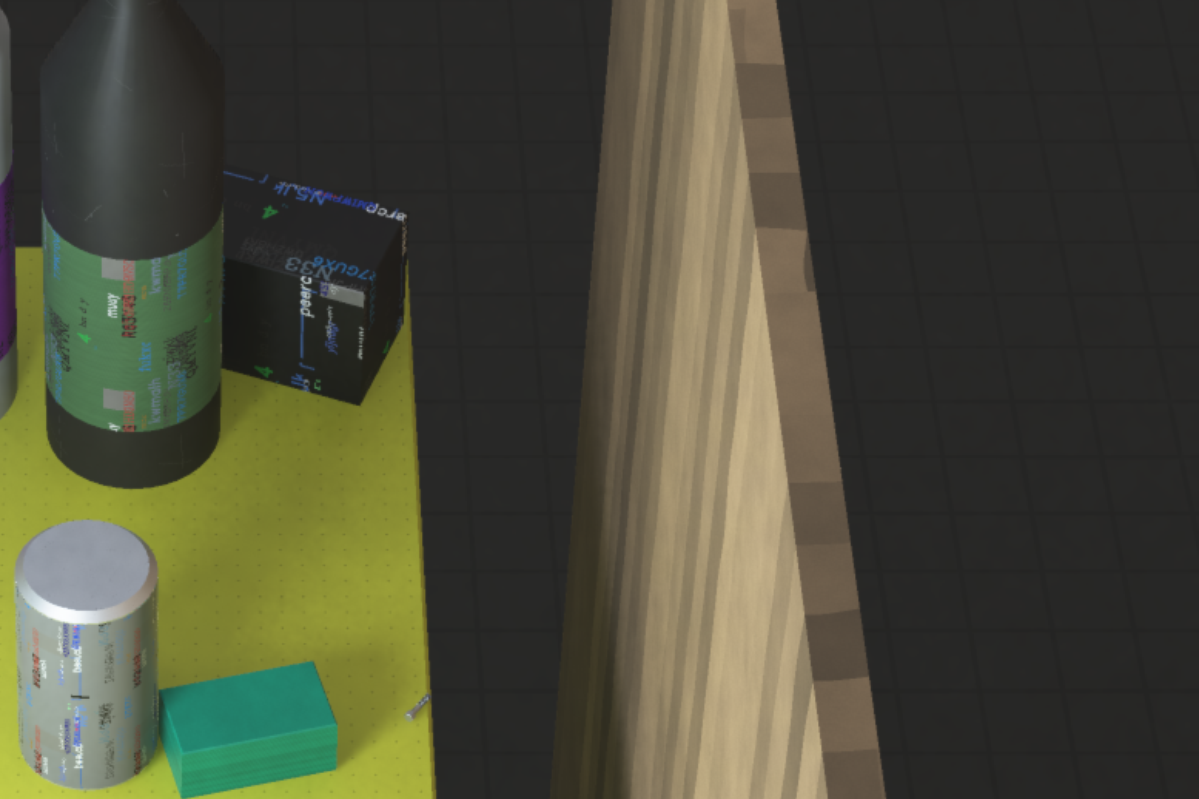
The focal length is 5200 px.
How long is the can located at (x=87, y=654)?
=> About 0.13 m.
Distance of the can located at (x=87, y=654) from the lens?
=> About 2.38 m.
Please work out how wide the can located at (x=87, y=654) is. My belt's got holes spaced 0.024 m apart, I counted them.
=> About 0.06 m.
